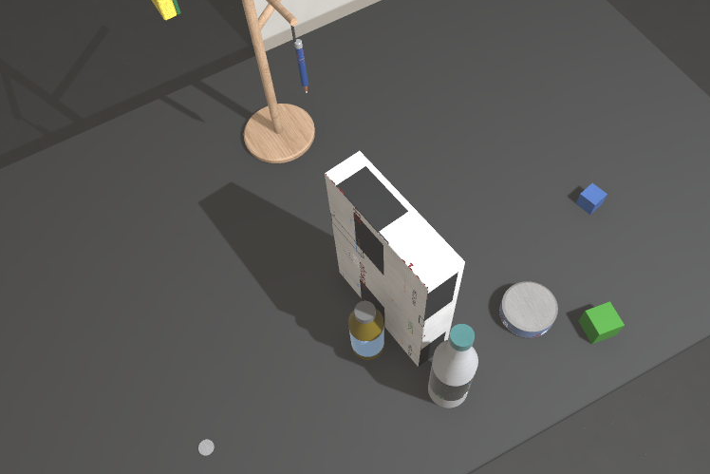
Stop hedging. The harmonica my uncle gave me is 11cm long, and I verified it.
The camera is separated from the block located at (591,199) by 113cm.
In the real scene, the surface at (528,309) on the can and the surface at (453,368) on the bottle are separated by 23cm, point to point.
